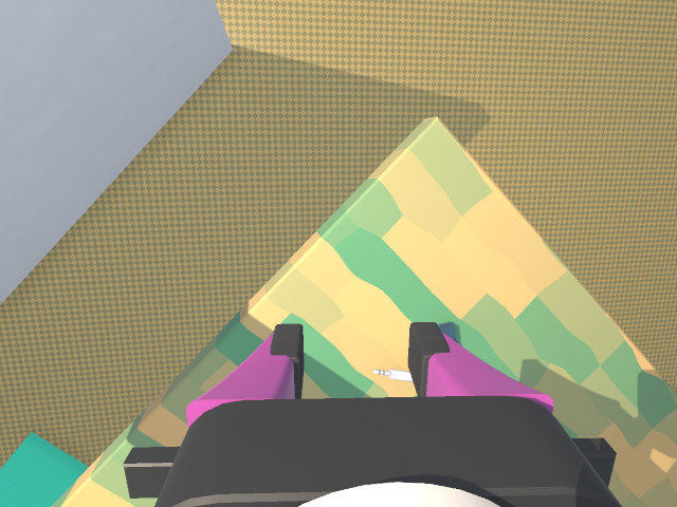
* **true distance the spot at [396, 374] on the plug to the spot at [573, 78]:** 121.4 centimeters
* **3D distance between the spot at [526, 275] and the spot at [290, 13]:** 98 centimeters
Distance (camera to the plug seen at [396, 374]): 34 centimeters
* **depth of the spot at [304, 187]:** 117.3 centimeters
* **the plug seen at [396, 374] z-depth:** 34 centimeters
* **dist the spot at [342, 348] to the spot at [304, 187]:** 87.9 centimeters
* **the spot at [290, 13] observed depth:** 106.8 centimeters
